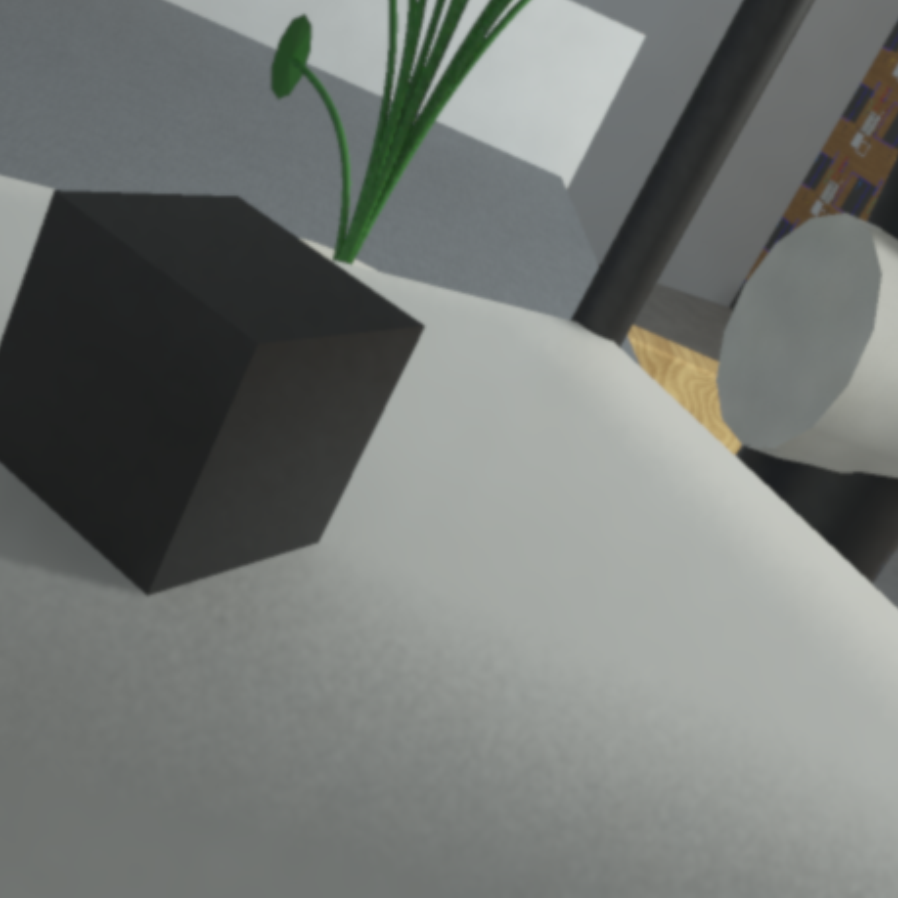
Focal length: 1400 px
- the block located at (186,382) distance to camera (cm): 21.3
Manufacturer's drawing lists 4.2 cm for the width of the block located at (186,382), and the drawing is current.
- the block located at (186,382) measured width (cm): 4.2
